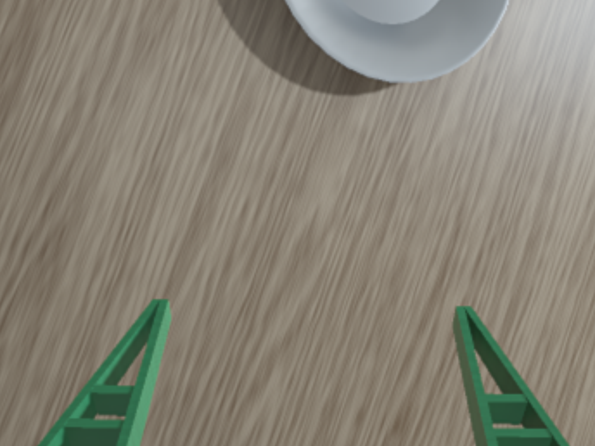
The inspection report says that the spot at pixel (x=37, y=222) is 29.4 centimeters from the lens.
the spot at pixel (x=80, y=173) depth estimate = 29.8 centimeters
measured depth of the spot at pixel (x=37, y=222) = 29.4 centimeters
